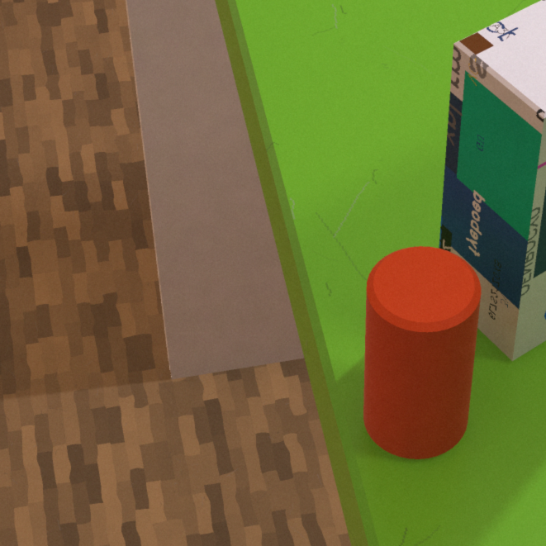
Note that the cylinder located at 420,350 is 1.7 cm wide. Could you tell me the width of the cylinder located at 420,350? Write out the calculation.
Physical size = 1.7 cm, as given
There's nothing to calculate: the width is 1.7 cm.
